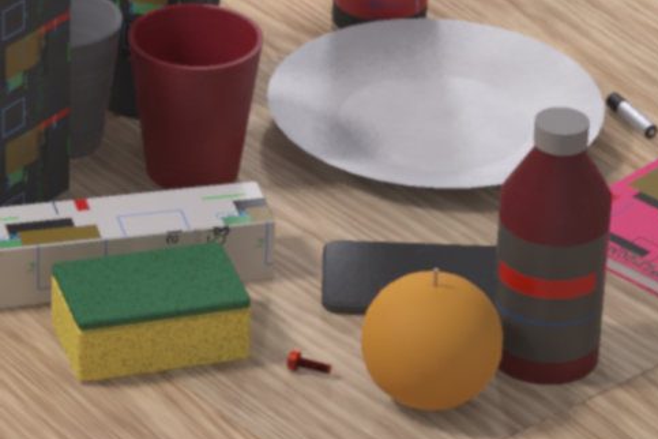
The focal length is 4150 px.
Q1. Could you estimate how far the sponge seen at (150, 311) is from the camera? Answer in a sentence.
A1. The depth is 2.26 m.

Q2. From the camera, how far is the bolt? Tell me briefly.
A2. Looks like 2.28 m.

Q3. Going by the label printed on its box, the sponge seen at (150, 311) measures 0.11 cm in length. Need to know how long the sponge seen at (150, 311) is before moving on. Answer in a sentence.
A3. 0.11 cm can't be right. It looks like about 0.11 m.

